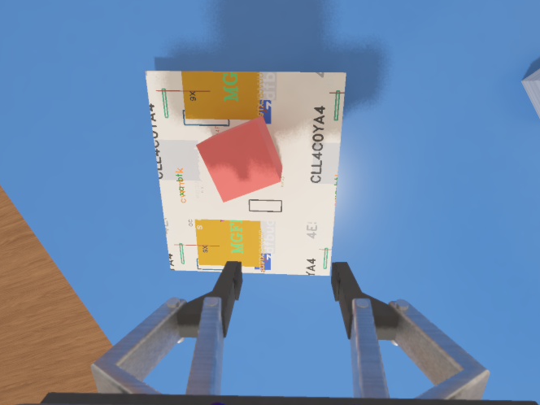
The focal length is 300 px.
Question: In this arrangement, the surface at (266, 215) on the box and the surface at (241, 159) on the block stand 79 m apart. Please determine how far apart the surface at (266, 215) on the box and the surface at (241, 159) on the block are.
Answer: About 79 millimetres, going by the photo. Is 79 m a typo?

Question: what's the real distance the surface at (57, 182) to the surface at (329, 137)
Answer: My estimate is 281 millimetres.

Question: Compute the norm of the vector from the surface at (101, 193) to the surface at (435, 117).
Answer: Estimated: 337 millimetres.

